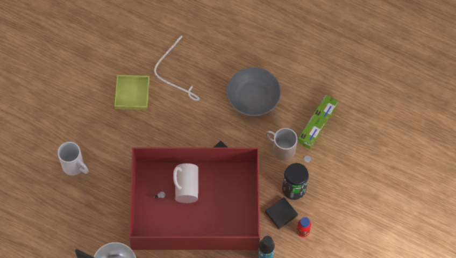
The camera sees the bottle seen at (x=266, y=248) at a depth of 11.2ft.
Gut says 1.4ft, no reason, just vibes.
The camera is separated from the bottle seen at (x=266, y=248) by 11.2ft.
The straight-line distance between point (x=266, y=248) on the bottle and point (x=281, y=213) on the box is 0.6ft.
